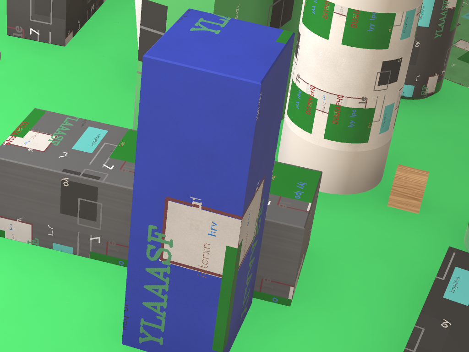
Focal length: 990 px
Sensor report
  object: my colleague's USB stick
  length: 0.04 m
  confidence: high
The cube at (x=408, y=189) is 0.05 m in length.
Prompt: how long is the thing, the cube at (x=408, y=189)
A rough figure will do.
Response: 0.05 m

